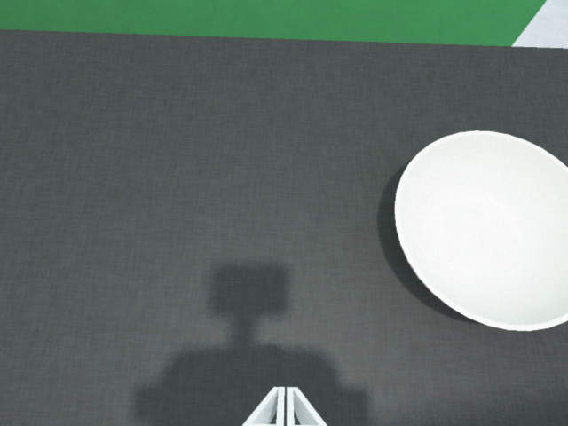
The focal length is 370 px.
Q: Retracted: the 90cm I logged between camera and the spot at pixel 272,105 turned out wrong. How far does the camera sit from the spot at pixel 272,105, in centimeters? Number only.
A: 32
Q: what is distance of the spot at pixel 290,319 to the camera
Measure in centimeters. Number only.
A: 25.8
